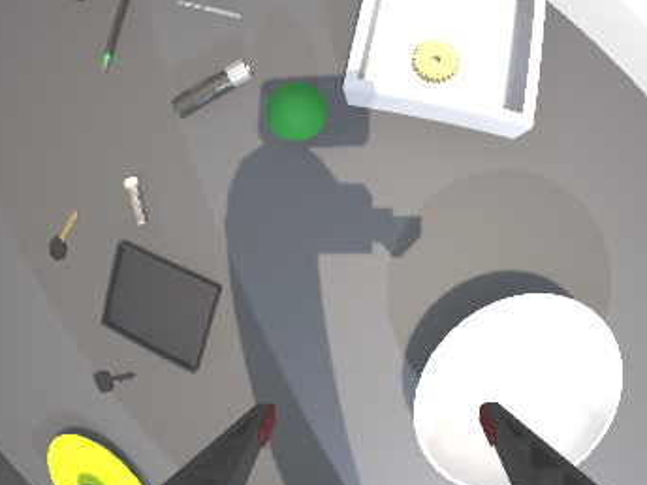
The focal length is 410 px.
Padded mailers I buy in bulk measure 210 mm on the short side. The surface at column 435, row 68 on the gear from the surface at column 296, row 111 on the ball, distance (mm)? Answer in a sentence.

As the crow flies, the surface at column 435, row 68 on the gear to the surface at column 296, row 111 on the ball is 107 mm.

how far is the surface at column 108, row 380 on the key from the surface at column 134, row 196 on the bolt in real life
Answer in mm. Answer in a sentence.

Taking depth into account, the surface at column 134, row 196 on the bolt and the surface at column 108, row 380 on the key are 175 mm apart.

